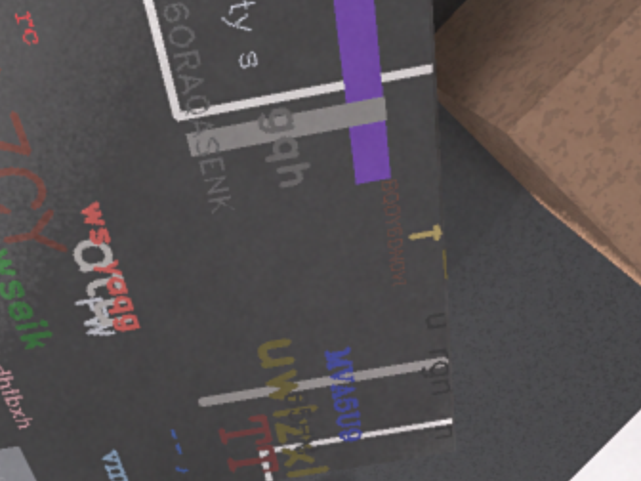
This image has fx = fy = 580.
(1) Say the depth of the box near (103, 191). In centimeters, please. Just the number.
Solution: 8.6
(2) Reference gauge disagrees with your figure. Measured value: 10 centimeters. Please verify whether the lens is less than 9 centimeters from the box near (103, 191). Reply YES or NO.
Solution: NO
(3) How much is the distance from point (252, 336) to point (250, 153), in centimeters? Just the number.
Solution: 3.9
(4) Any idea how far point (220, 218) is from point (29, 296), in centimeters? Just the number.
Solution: 4.1
